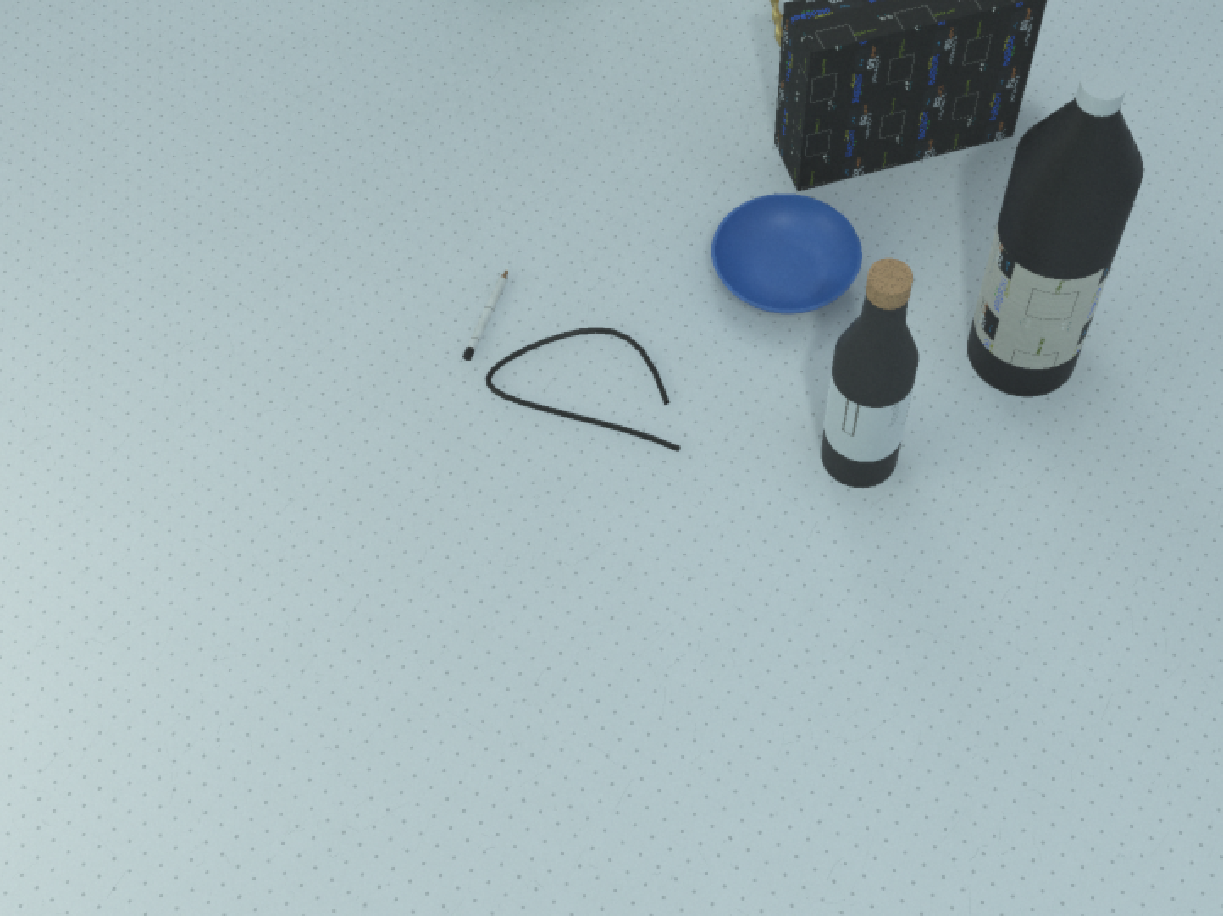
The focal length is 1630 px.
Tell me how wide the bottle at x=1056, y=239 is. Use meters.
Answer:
0.084m.
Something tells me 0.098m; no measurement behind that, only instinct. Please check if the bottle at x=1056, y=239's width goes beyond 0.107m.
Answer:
No.
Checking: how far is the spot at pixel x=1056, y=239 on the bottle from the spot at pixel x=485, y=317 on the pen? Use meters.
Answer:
0.47m.
